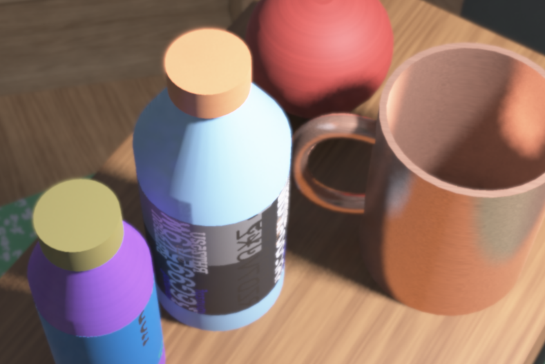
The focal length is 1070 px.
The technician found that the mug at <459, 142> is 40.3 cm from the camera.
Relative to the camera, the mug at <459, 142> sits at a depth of 40.3 cm.
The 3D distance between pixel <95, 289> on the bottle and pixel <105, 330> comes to 1.8 cm.
